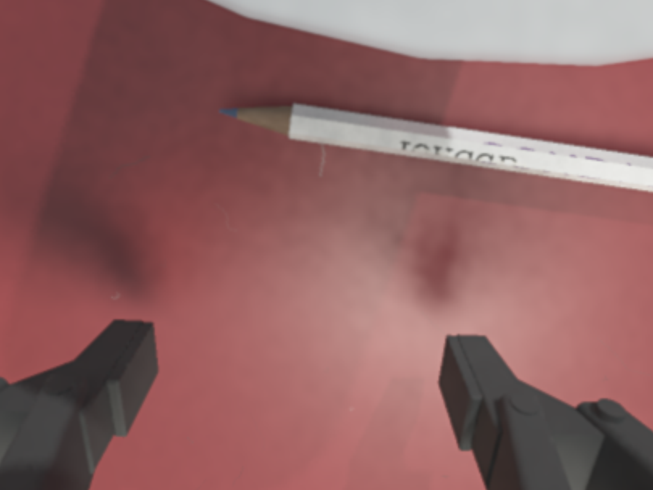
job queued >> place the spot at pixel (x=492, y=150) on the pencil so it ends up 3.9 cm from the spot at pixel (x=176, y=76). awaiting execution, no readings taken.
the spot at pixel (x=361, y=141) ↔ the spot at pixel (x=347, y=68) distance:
1.6 cm
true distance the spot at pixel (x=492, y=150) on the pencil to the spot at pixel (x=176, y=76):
6.8 cm
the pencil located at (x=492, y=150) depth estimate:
9.9 cm
